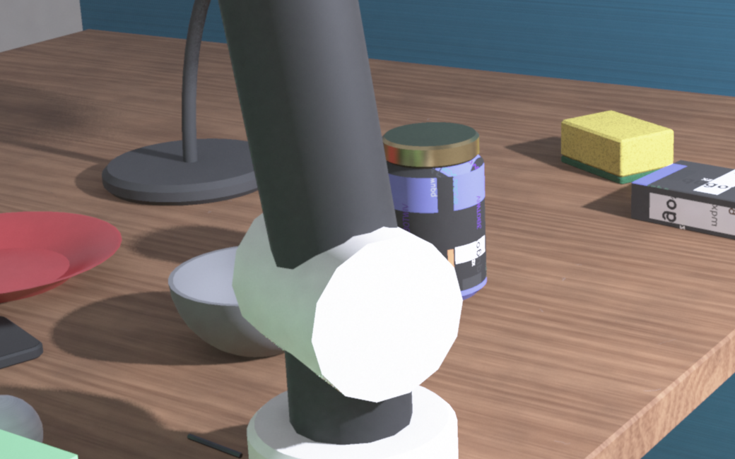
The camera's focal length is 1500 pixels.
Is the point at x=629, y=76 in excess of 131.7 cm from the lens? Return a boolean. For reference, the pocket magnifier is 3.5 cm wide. true
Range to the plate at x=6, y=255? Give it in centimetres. 112.9 cm
